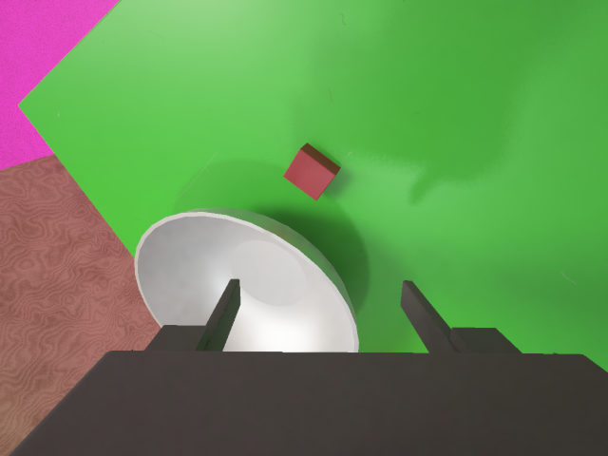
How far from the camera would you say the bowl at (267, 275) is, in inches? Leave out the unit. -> 11
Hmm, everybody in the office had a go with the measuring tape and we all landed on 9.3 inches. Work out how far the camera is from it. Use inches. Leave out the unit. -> 9.3
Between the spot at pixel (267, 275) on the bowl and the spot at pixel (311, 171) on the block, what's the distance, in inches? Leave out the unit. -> 4
